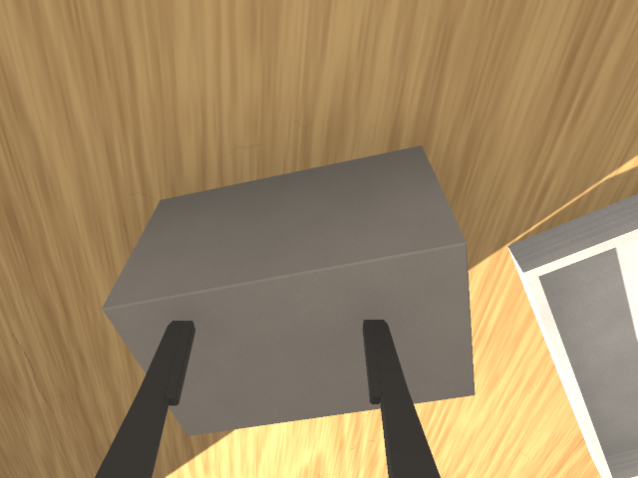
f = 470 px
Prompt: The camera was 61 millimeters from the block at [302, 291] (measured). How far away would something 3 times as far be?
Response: Going by the figure you gave, it's 183 millimeters.

